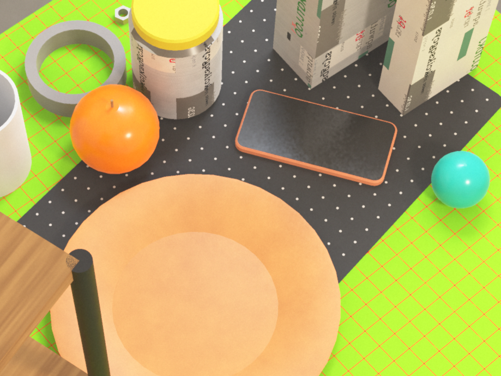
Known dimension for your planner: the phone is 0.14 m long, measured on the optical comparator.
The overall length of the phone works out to 0.14 m.
